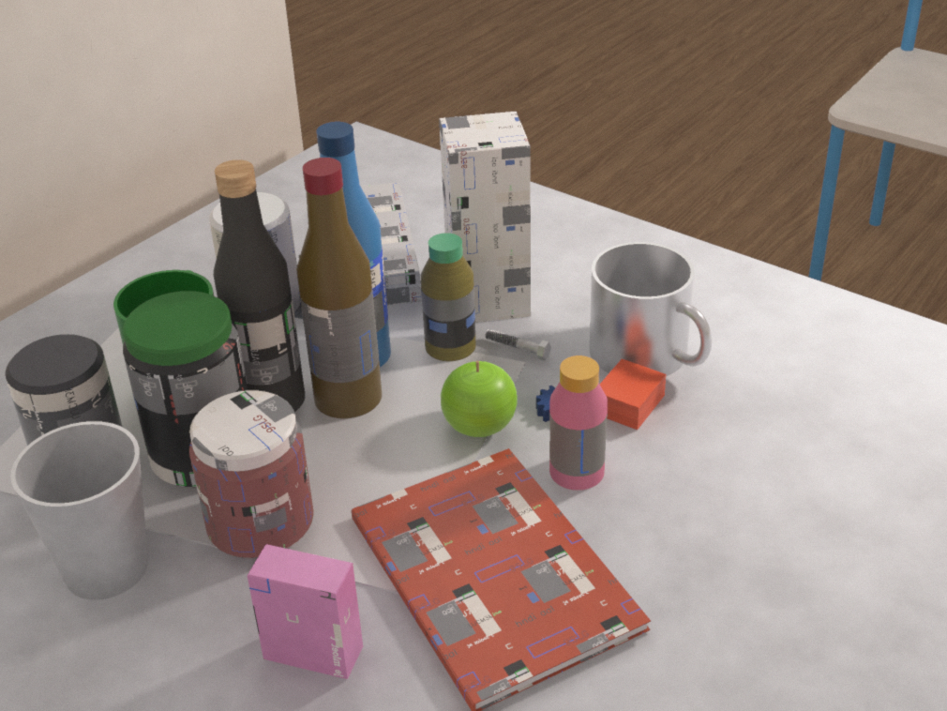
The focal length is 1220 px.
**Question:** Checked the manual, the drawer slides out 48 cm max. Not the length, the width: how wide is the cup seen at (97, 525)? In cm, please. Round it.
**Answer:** About 8 cm.

